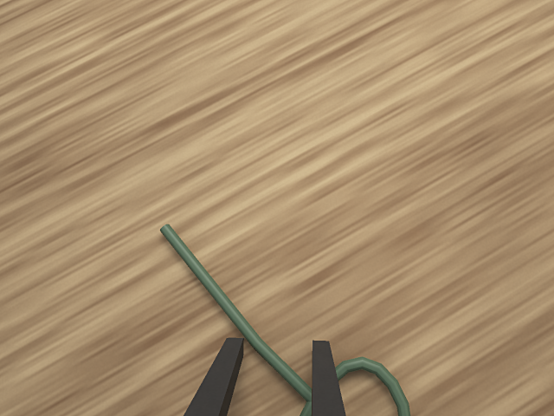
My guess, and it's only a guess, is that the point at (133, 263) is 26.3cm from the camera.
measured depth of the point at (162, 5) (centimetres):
22.3
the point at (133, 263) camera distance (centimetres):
18.9
